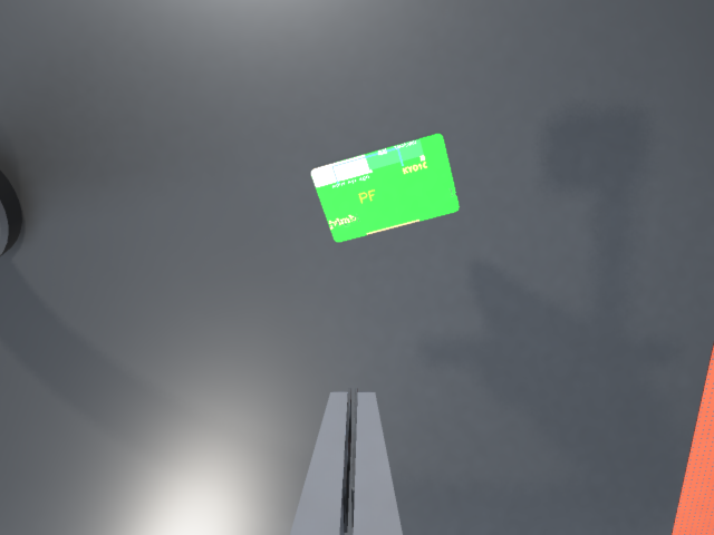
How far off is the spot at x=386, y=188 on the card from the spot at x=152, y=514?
385 mm.
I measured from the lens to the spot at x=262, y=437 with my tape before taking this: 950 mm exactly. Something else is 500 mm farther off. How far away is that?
1450 mm.
